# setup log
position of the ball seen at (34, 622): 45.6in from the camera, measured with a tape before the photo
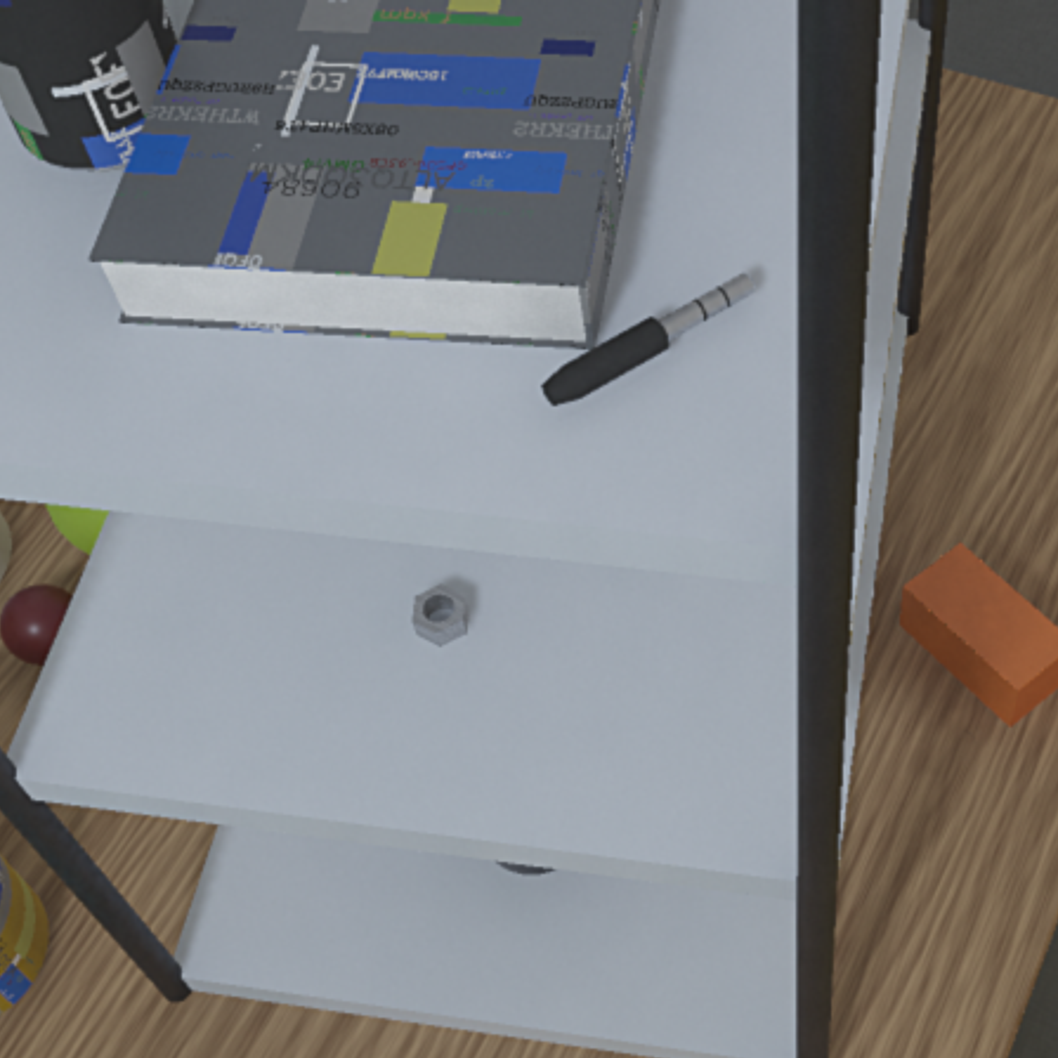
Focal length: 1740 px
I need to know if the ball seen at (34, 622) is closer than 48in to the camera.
yes
